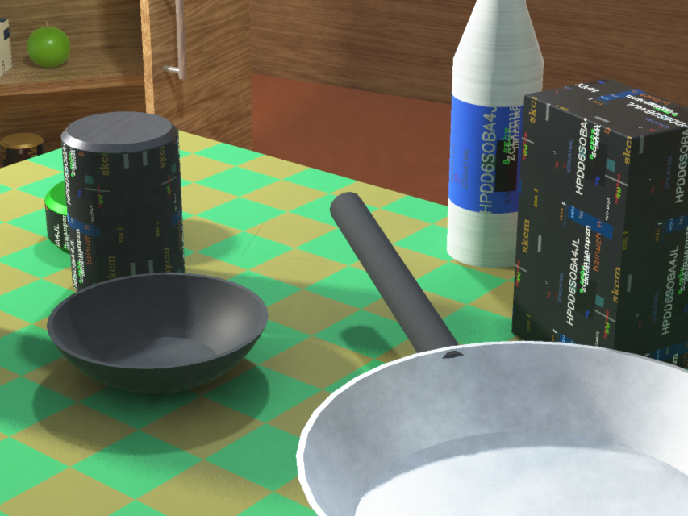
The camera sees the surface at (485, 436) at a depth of 30.6 in.
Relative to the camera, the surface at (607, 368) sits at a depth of 30.6 in.
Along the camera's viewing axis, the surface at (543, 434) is 30.7 in out.
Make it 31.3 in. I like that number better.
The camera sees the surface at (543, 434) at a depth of 30.7 in.
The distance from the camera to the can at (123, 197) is 35.4 in.
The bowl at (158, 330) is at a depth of 34.9 in.
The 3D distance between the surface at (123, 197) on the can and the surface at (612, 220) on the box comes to 12 in.
